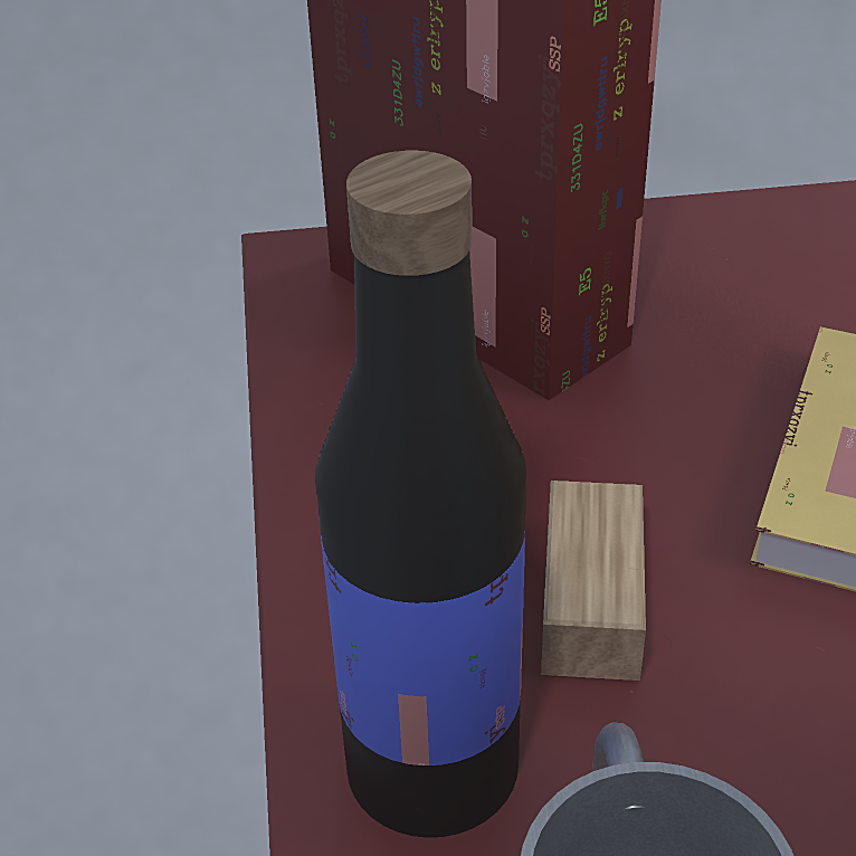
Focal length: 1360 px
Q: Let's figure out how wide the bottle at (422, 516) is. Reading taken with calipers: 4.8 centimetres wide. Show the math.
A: Real size ≈ 4.8 cm (as stated)
So the width is 4.8 cm.
